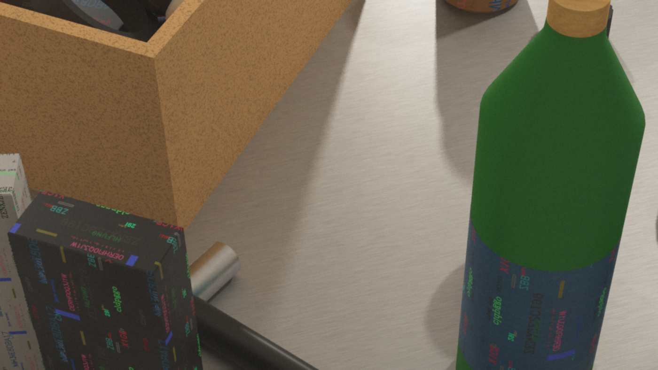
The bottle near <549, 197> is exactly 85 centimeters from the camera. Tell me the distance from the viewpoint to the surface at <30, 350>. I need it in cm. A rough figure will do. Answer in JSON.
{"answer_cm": 107}
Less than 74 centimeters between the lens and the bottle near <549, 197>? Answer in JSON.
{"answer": false}
